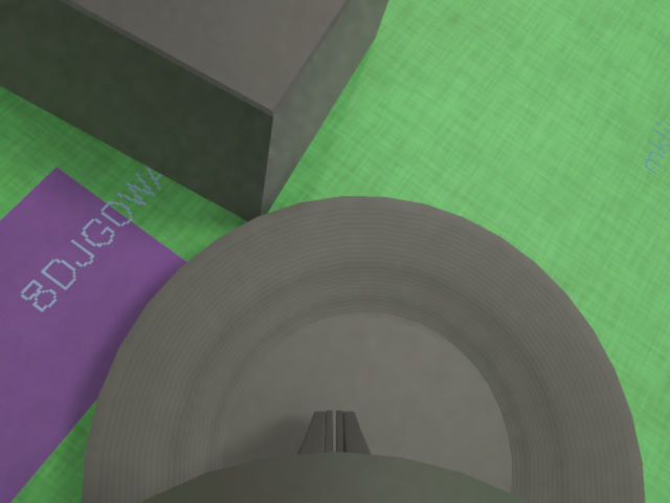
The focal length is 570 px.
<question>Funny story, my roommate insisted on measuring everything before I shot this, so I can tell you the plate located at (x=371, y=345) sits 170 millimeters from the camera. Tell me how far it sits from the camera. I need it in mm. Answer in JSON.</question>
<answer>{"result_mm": 170}</answer>
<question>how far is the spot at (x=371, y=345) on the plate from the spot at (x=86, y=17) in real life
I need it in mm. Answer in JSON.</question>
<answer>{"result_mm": 112}</answer>
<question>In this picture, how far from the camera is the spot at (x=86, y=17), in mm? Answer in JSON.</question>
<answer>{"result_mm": 119}</answer>
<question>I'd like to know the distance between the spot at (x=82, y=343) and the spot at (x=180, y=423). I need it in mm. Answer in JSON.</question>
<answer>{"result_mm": 38}</answer>
